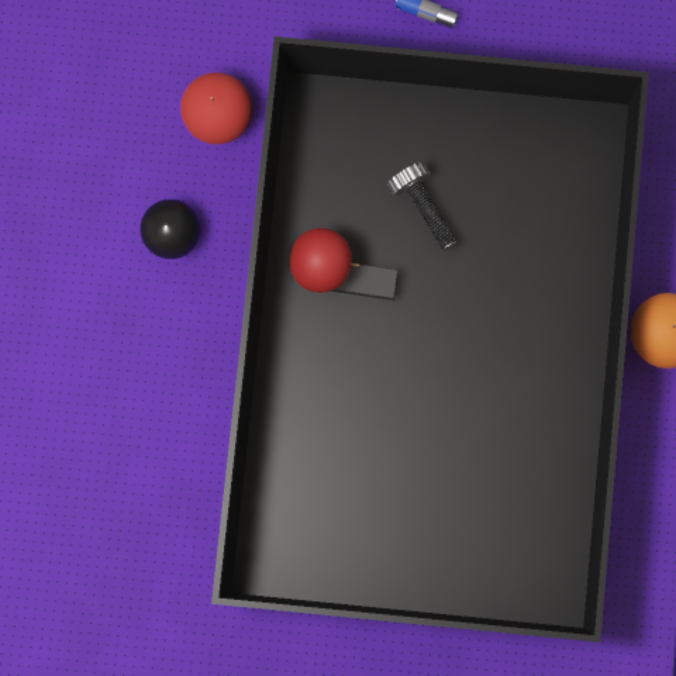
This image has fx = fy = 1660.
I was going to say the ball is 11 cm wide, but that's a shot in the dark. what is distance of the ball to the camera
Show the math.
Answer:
Physical size ~ 6.4 cm
Endpoints: (149, 208), (191, 249)
Apparent size = sqrt((191 - 149)**2 + (249 - 208)**2) = 59 px
Depth = focal length * physical size / apparent size = 1660 * 6.4 / 59 = 180.1 cm
